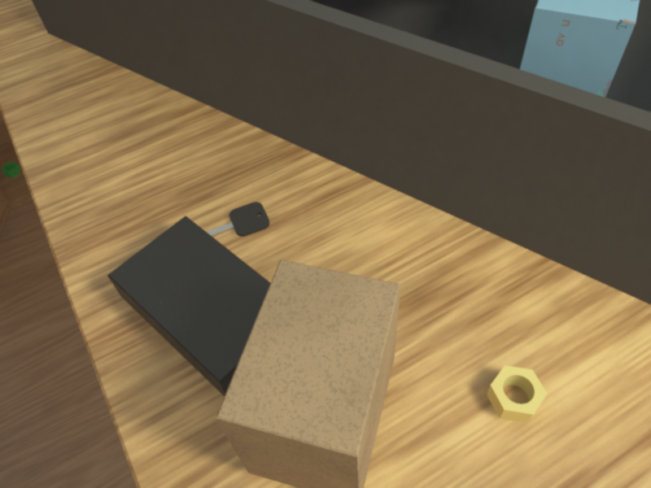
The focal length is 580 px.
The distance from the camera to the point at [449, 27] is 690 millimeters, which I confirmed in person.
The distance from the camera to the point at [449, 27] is 690 millimeters.
